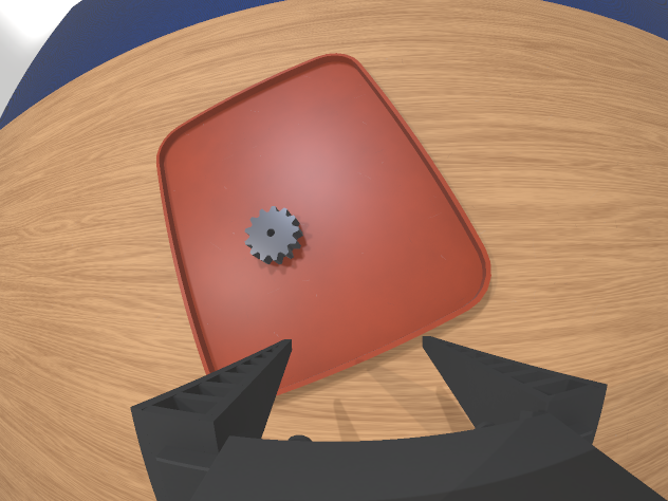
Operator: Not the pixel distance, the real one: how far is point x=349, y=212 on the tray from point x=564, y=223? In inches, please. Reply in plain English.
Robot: I'd say 7.2in.
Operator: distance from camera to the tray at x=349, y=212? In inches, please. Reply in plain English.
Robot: Around 9.7in.
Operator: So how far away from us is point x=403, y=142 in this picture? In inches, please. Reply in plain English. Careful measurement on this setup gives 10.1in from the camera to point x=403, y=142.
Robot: 10.1in.
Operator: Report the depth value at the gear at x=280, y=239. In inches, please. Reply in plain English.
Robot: 9.3in.
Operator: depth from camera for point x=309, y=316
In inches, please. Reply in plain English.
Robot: The camera is 9.1in from point x=309, y=316.
